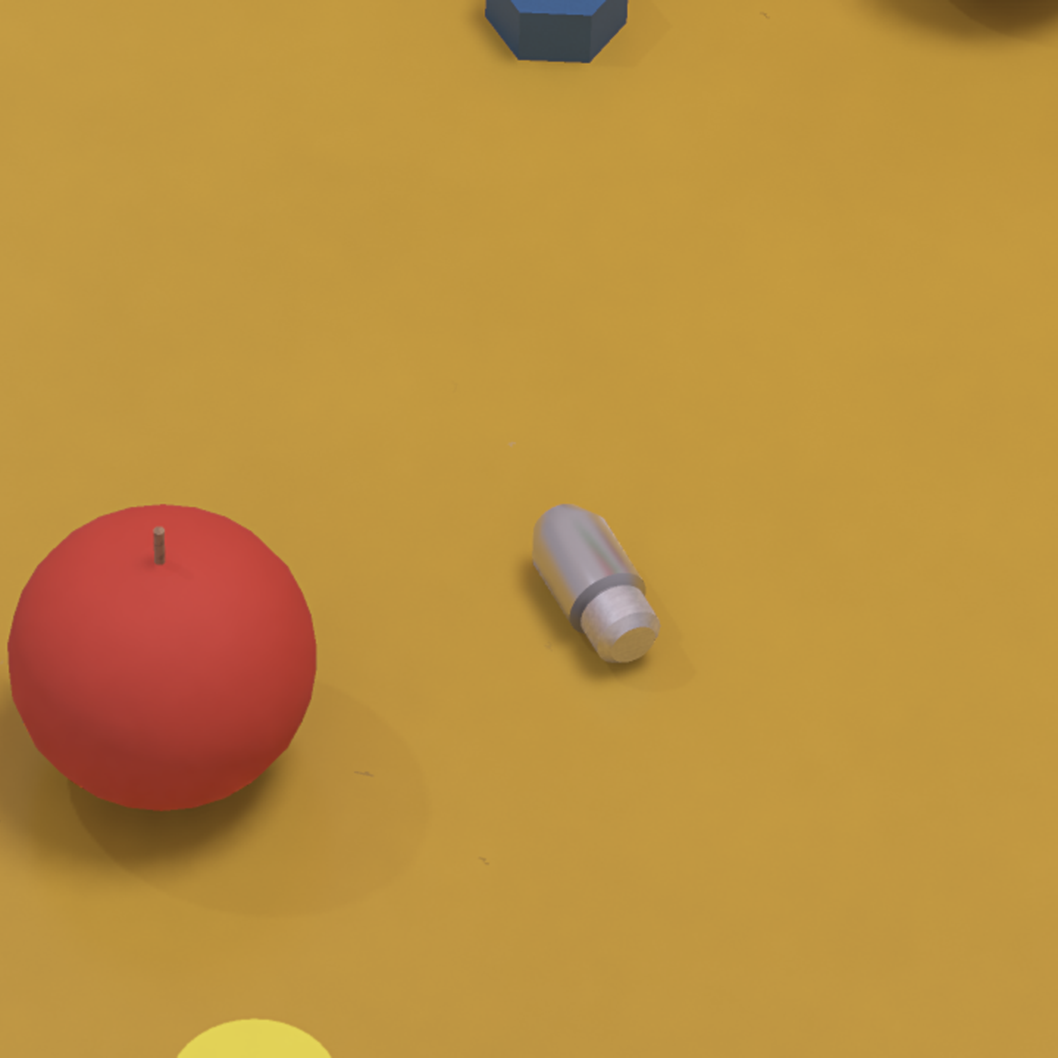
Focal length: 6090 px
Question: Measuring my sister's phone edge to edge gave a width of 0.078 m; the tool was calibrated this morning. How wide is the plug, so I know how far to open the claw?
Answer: Width-wise, the plug comes in at 0.02 m.

